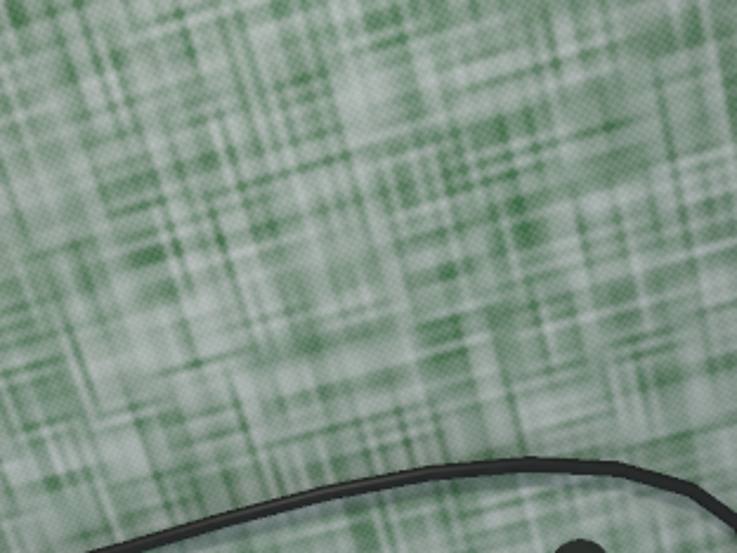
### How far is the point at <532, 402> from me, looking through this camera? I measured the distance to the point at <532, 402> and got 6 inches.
6 inches

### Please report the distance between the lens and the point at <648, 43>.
Around 6 inches

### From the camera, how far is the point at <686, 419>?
Around 6 inches

